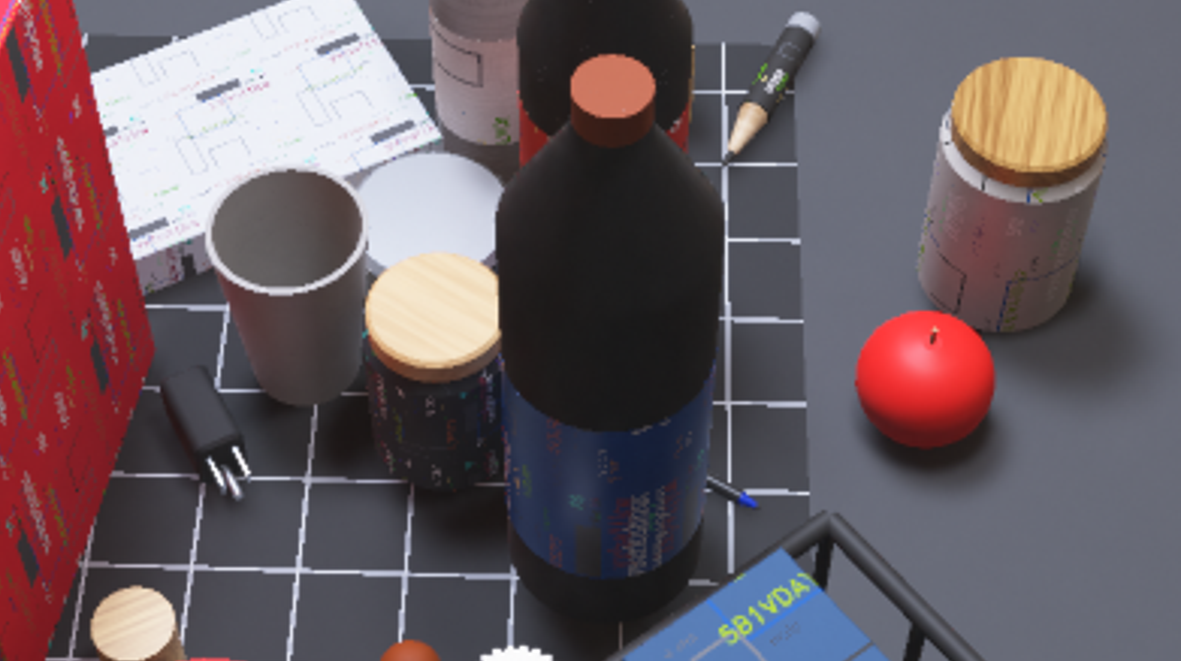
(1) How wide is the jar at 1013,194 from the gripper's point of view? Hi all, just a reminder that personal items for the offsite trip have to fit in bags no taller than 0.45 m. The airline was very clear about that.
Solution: 0.07 m.
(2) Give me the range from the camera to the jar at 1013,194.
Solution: 1.086 m.
